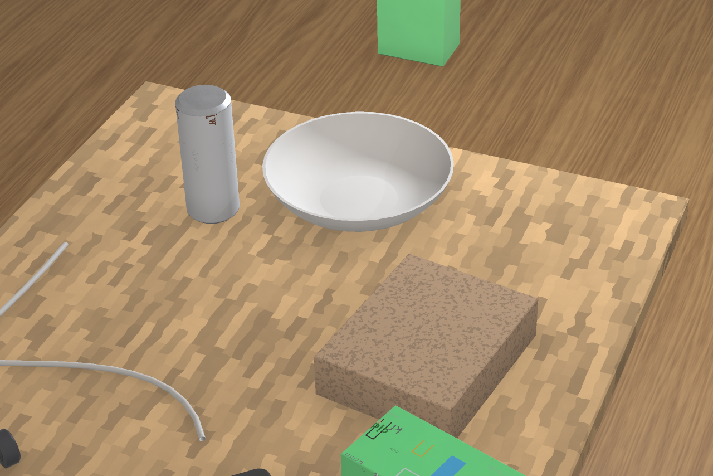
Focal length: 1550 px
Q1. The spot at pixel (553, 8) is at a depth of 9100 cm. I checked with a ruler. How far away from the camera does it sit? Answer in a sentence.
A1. I think there's been a mix-up: it looks like 315.3 cm, not 9100 cm.

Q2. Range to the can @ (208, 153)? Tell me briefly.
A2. Maybe 148.3 cm.

